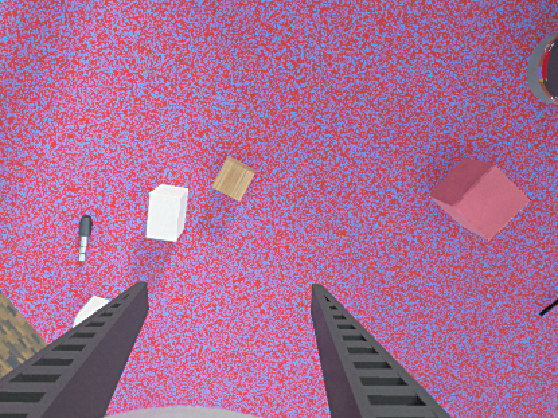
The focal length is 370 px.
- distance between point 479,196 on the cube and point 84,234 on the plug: 39.2 cm
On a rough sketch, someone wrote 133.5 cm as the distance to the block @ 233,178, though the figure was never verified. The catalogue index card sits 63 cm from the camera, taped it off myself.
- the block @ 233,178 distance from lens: 35.5 cm
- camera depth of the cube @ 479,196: 35.3 cm
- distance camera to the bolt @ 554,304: 44 cm
